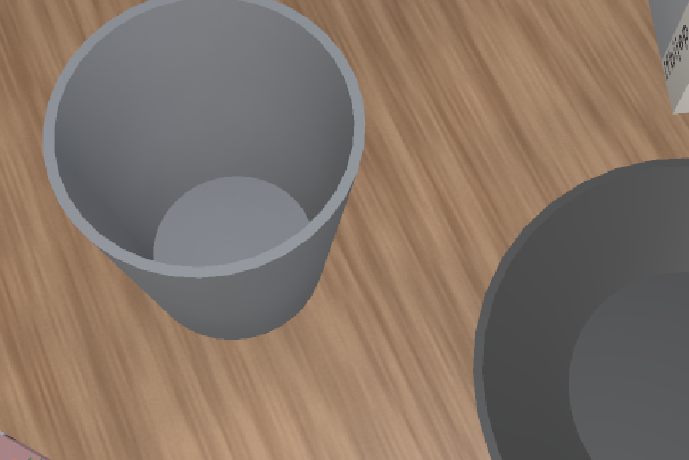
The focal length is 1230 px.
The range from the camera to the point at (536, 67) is 17.7 in.
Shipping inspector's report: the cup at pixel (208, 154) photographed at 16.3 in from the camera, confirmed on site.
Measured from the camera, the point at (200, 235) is 16.5 in away.
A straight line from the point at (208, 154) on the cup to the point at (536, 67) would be 4.9 in long.
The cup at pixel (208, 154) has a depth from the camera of 16.3 in.
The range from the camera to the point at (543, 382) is 15.6 in.
